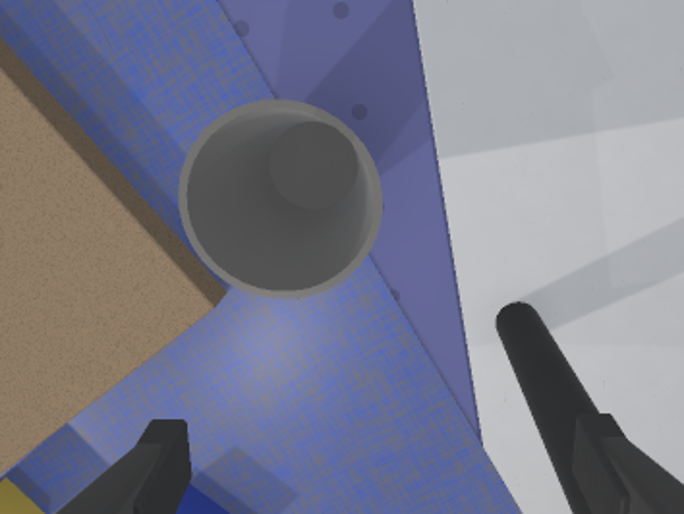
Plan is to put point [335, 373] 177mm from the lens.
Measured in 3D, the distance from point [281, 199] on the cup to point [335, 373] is 103mm.
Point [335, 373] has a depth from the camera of 312mm.
